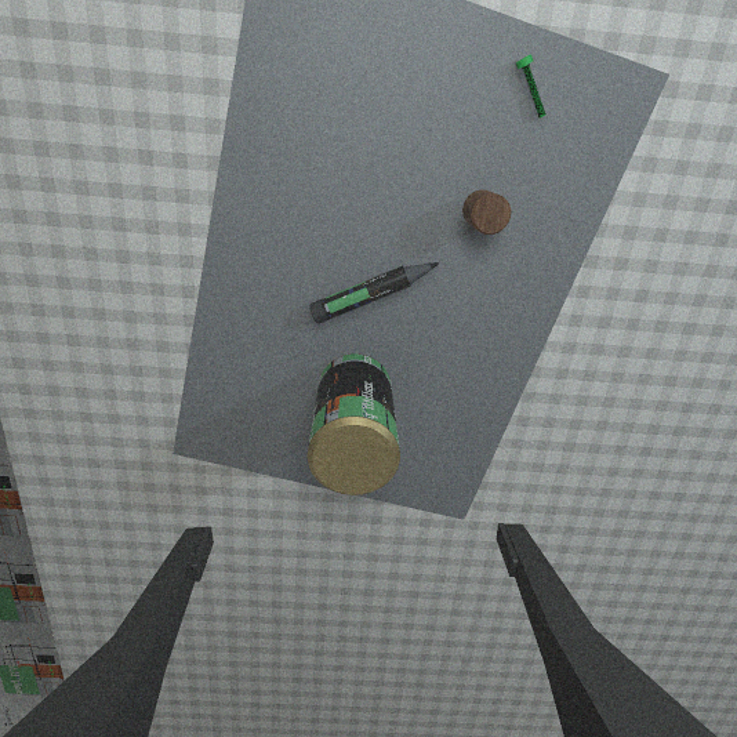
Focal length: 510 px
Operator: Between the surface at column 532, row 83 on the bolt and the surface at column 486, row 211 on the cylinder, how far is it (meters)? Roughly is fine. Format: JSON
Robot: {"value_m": 0.1}
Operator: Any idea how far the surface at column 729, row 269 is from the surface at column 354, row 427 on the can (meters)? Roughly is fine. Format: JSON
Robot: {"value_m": 0.35}
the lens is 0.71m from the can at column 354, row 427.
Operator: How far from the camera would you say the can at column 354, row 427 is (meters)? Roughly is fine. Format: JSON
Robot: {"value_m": 0.71}
